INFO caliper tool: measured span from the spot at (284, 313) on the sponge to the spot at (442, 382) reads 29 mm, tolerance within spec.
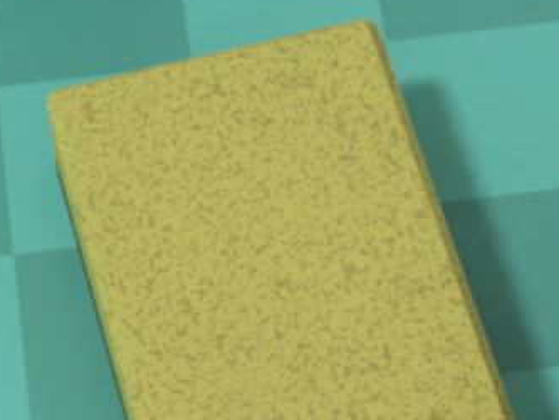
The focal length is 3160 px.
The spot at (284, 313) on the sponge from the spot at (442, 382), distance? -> 29 mm
